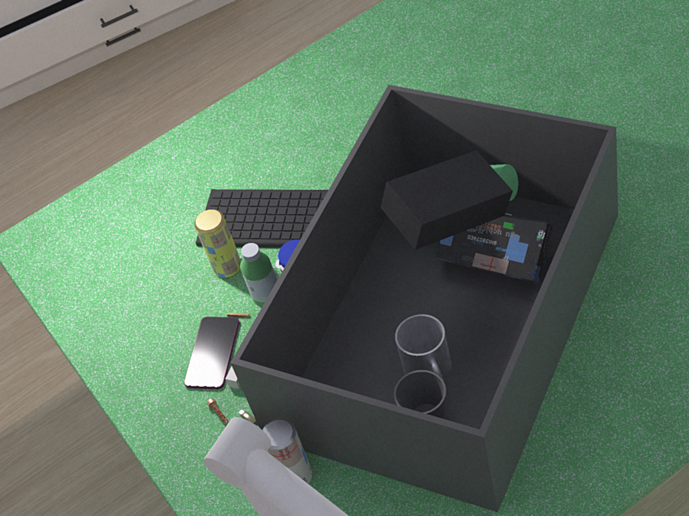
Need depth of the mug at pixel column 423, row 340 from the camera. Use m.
2.1 m
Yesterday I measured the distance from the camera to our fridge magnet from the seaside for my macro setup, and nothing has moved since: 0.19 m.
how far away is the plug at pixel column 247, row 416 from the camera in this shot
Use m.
2.09 m
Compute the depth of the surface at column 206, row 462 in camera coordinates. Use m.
1.53 m
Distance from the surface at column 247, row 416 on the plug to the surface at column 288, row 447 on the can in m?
0.2 m
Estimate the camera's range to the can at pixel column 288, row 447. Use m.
1.91 m
